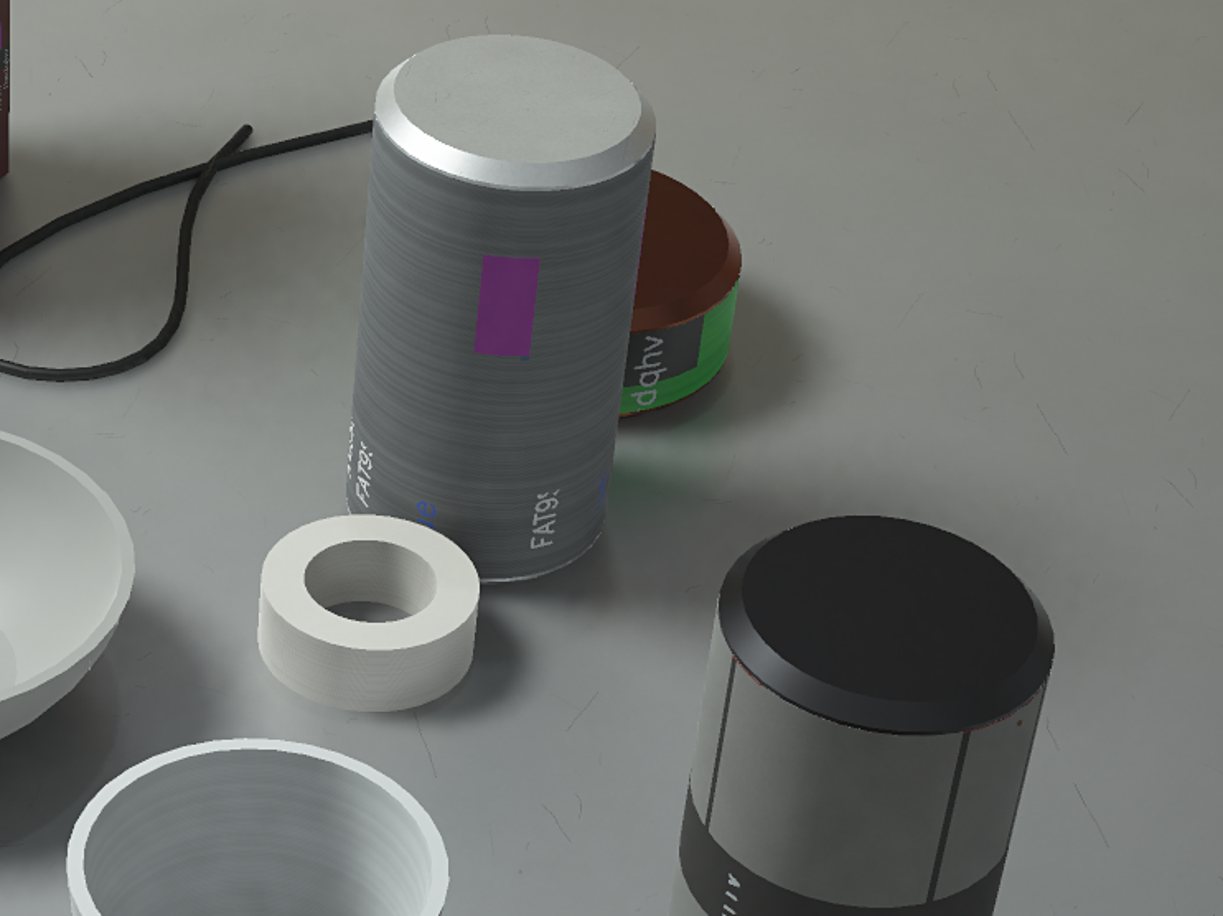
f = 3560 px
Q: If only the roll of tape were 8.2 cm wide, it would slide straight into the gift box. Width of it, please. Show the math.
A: Distance from the camera ≈ 84.0 cm
Edge pixels: (259, 606), (475, 619)
Size in the image = √((475 − 259)² + (619 − 606)²) = 216 px
True size = distance from the camera × size in the image ÷ focal length = 84.0 × 216 ÷ 3560 = 5.1 cm
